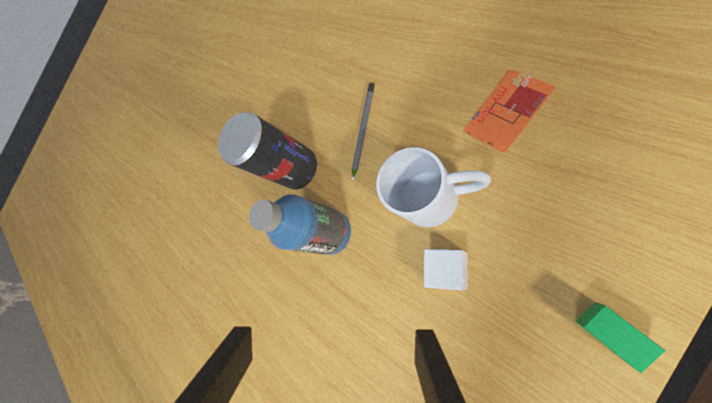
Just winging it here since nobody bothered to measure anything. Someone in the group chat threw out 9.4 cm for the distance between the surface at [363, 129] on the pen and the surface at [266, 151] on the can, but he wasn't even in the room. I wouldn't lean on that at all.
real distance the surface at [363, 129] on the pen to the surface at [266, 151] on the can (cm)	13.4
